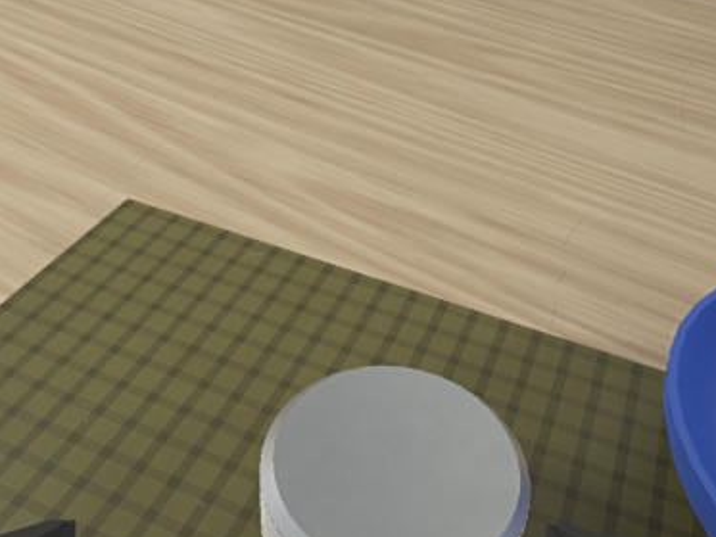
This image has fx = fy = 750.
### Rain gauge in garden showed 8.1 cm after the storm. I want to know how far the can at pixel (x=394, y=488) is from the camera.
Around 22.6 cm.

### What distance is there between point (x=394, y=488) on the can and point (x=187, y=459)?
Around 8.5 cm.

